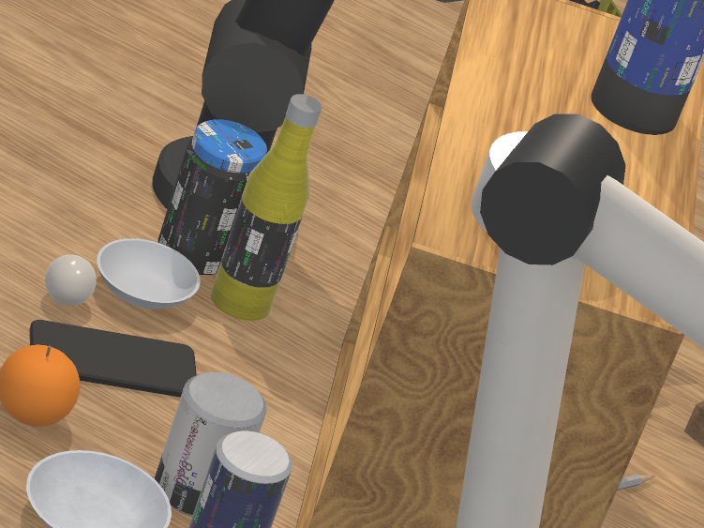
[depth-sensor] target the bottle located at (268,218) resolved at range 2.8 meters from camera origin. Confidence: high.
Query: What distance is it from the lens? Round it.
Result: 2.8 meters
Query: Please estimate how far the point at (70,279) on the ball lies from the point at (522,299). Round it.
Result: 0.8 meters
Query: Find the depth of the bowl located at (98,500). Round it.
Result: 2.6 meters
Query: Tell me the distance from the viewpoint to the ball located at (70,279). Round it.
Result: 2.8 meters
